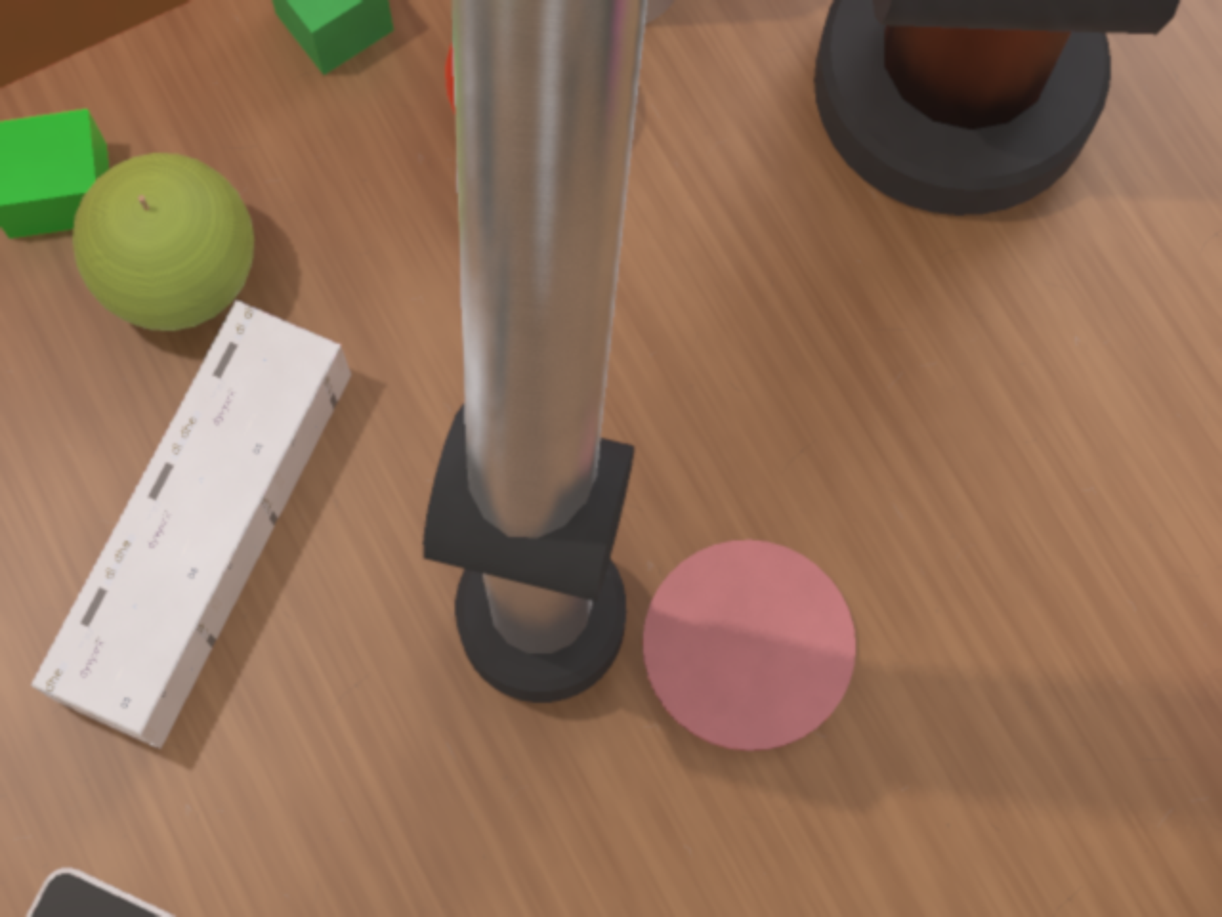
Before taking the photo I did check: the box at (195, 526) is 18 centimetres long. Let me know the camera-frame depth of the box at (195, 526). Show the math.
Real size: about 18.0 cm (your figure)
Edge pixels: (95, 717), (295, 325)
Size in pixels = sqrt((295 - 95)^2 + (717 - 325)^2) = 440 px
Focal length: about 1910 px
Distance = focal length * real size / size in pixels = 1910 * 18.0 / 440 = 78.1 cm
